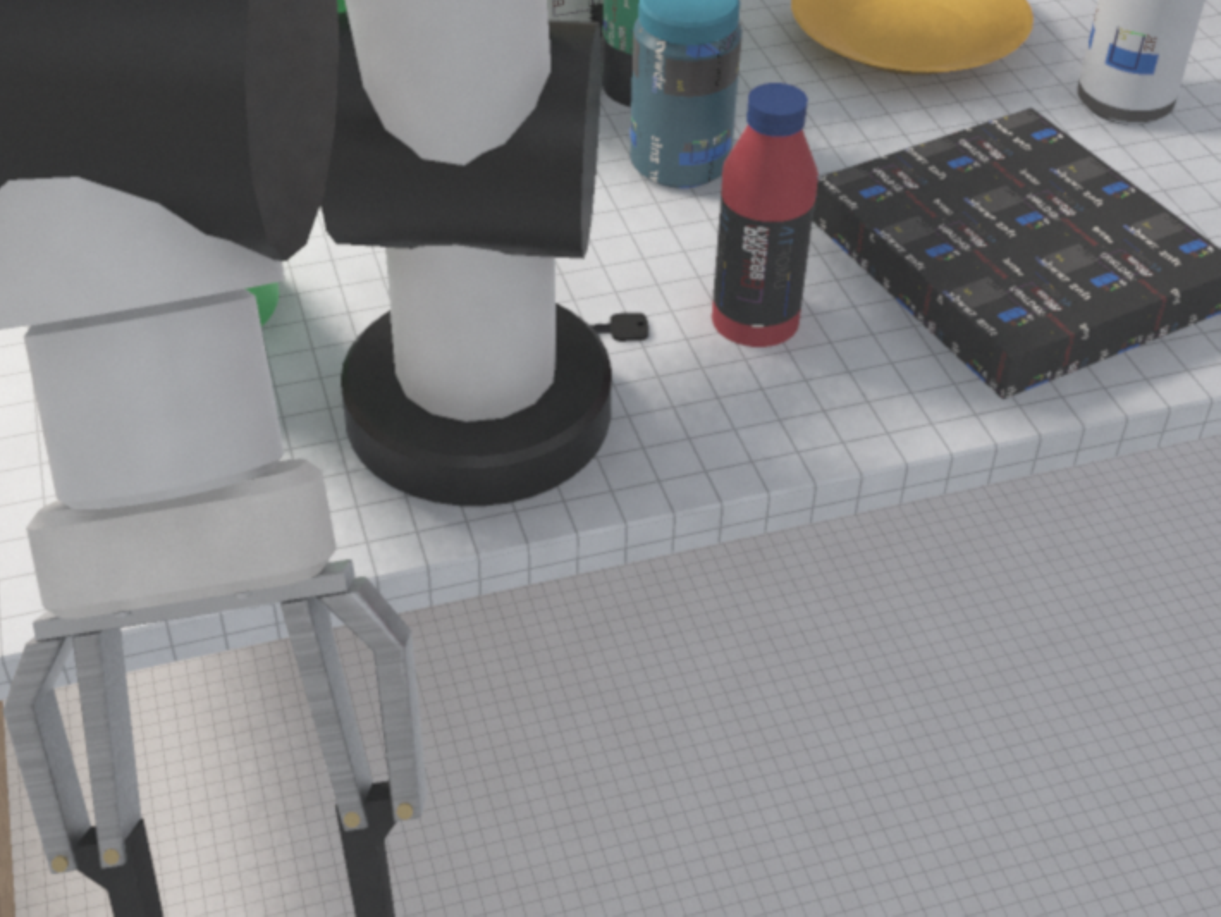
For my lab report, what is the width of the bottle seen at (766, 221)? 1.9 in
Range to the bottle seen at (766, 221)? 34.4 in
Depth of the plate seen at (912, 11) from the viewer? 46.8 in
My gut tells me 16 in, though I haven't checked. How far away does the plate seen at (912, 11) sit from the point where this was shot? 46.8 in
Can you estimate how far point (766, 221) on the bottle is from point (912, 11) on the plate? 15.4 in
